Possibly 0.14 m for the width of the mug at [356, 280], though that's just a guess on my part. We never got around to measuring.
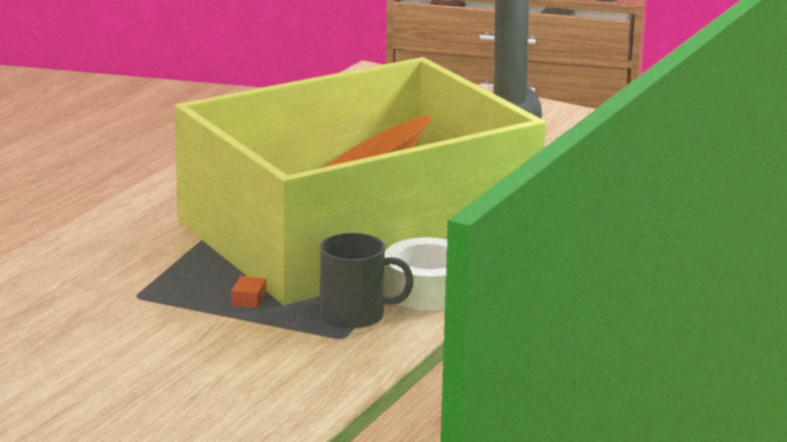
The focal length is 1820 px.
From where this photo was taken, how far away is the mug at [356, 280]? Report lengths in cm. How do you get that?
True size ≈ 11.5 cm
Endpoints: (320, 280), (413, 280)
Apparent size = 413 − 320 = 93 px
Depth = focal length × true size ÷ apparent size = 1820 × 11.5 ÷ 93 = 225.1 cm
